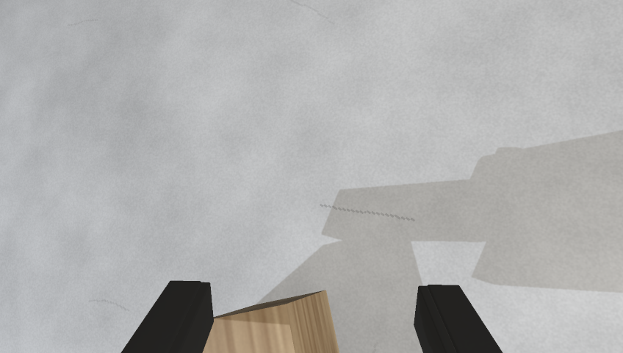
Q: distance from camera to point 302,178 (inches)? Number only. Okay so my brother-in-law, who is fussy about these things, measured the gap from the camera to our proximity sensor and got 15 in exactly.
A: 5
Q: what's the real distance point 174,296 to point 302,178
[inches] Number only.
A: 2
